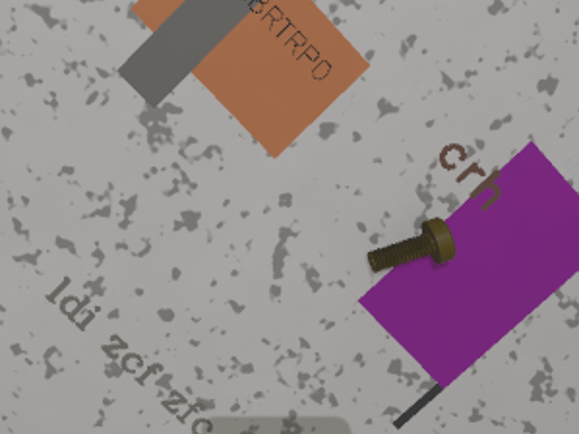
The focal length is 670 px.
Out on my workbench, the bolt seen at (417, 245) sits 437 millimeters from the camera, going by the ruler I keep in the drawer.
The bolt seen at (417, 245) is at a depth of 437 millimeters.
